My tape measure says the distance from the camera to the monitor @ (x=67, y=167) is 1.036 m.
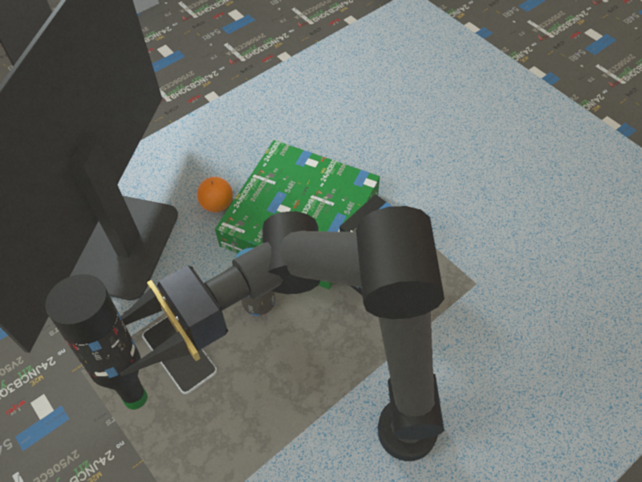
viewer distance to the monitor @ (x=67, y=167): 1.036 m
